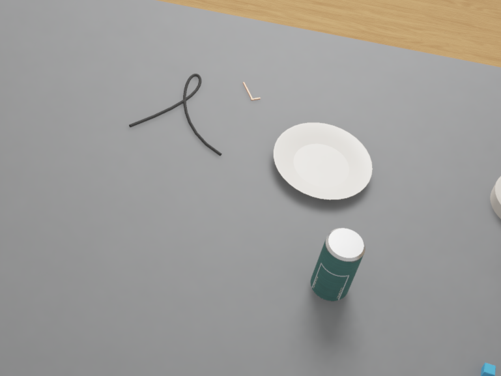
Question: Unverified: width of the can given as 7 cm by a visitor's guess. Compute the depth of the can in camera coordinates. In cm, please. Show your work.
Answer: True span: about 6.4 cm
Edge pixels: (319, 257), (356, 272)
Span in the image = sqrt((356 - 319)^2 + (272 - 257)^2) = 40 px
Focal length: about 1060 px
Depth = focal length * true span / span in the image = 1060 * 6.4 / 40 = 169.6 cm
